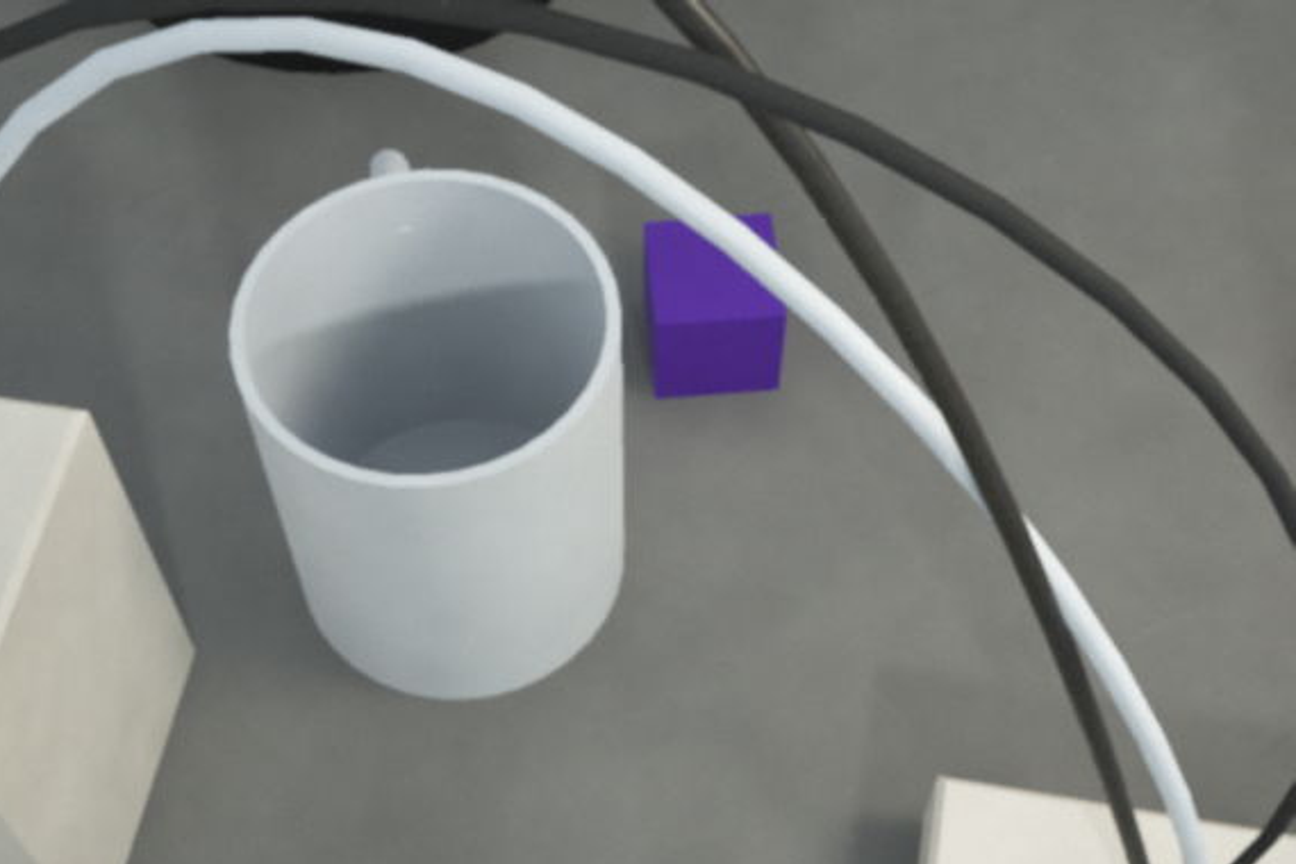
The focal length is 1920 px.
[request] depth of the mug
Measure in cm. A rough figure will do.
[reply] 54 centimeters.
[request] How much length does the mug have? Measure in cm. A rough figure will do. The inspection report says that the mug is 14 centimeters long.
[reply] 14 centimeters.
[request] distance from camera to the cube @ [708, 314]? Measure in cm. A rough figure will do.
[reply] 54 centimeters.
